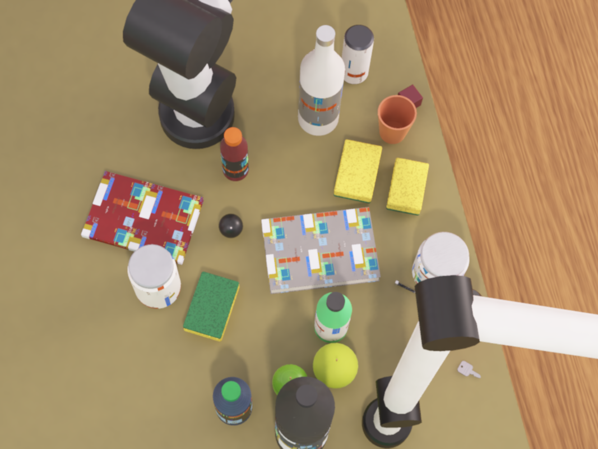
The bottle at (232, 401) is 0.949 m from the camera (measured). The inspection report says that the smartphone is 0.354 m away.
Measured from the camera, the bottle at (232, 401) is 0.949 m away.
